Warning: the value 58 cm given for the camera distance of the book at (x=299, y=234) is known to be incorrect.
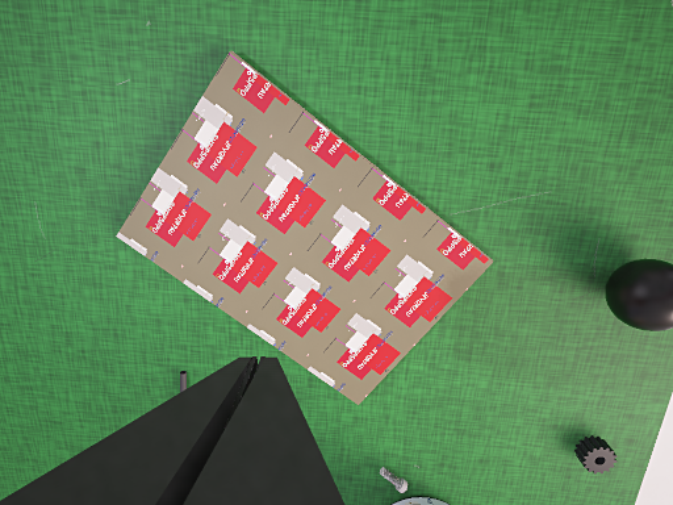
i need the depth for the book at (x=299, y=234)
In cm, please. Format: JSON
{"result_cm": 24.6}
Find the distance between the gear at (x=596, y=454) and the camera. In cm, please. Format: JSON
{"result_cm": 27.7}
